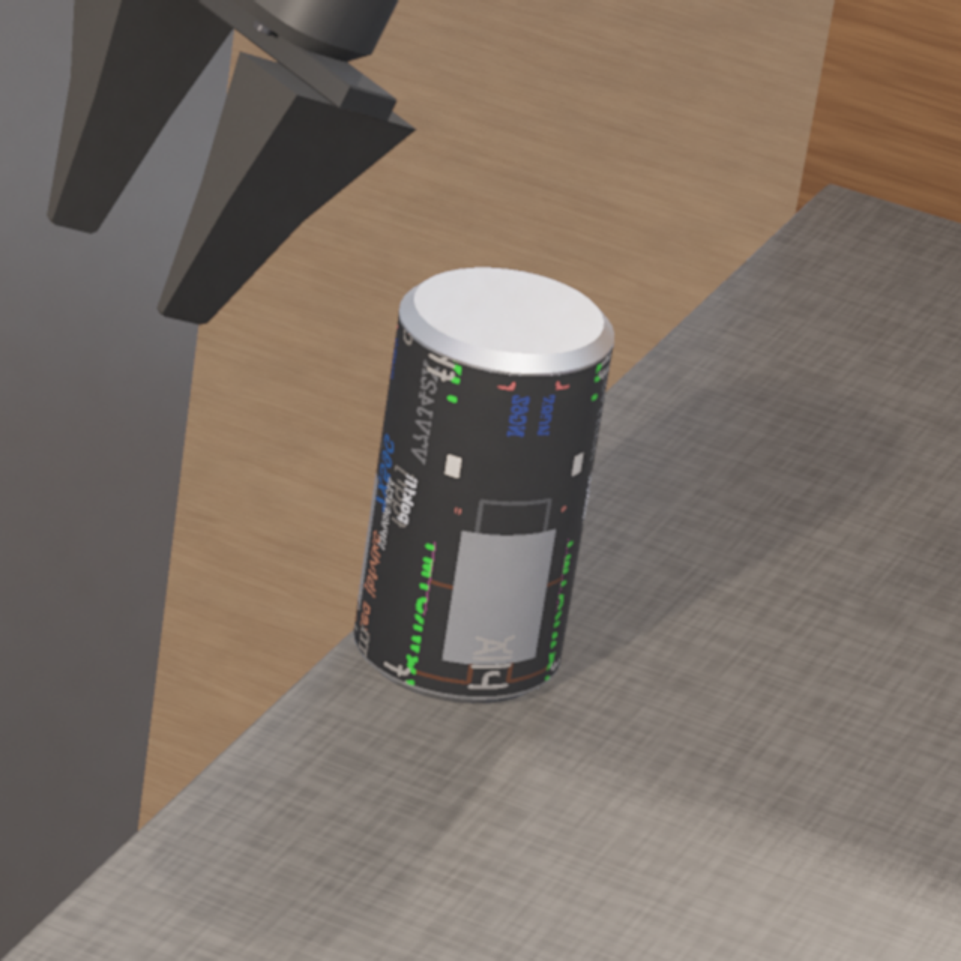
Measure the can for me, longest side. ~0.13 m
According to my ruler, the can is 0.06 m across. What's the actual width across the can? 0.06 m
